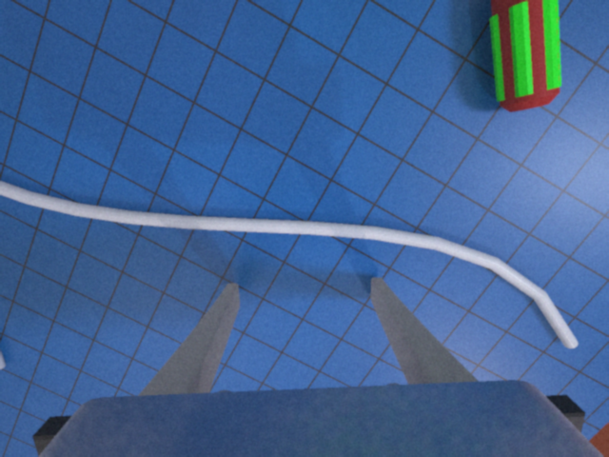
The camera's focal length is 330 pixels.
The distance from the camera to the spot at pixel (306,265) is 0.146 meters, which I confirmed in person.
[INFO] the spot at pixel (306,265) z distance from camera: 0.146 meters
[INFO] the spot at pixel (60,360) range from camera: 0.166 meters
